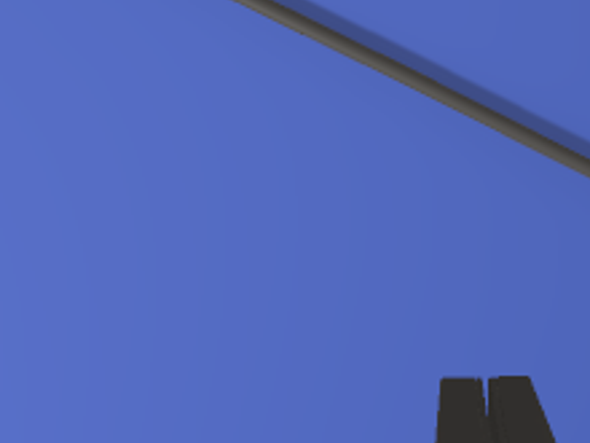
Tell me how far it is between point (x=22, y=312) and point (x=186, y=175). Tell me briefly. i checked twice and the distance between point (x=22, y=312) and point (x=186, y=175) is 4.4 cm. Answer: You said it's 4.4 cm.
